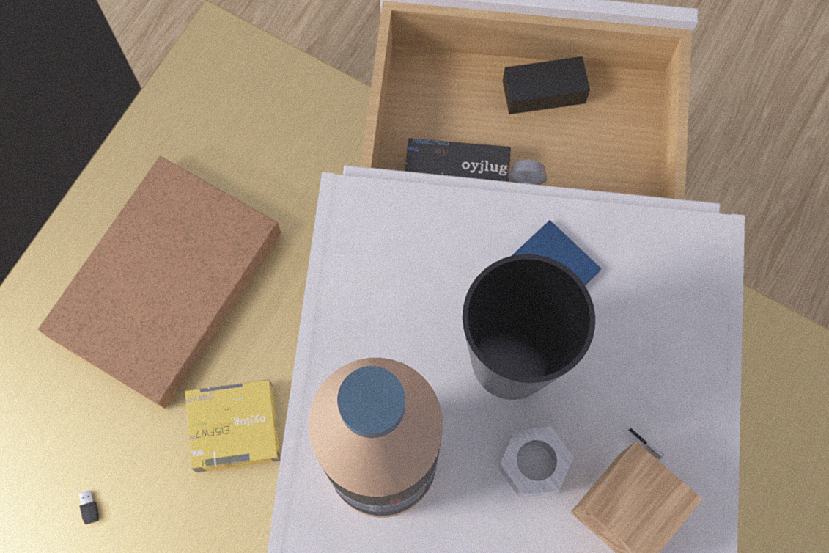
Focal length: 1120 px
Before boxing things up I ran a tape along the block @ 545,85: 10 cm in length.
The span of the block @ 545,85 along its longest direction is 10 cm.
